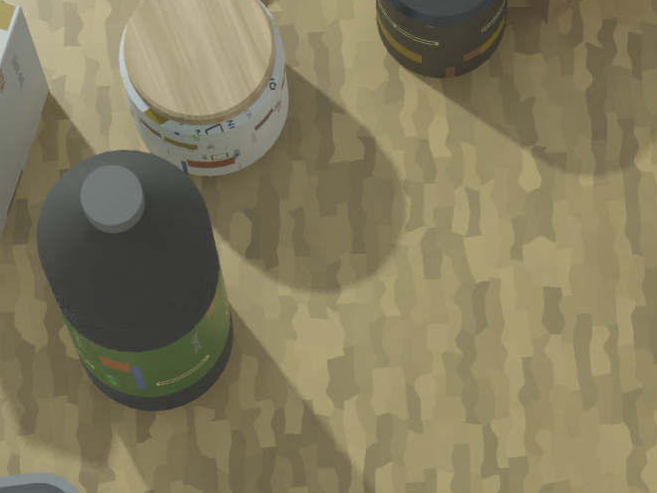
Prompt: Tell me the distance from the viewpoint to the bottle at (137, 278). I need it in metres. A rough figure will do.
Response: 1.9 meters

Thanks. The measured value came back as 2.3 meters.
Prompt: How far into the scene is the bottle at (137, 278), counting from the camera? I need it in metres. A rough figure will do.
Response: 2.3 meters

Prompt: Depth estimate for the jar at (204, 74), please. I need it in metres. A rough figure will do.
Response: 2.5 meters

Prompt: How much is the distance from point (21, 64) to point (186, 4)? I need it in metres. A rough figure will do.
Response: 0.1 meters

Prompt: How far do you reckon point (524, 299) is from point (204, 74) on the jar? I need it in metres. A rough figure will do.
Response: 0.3 meters

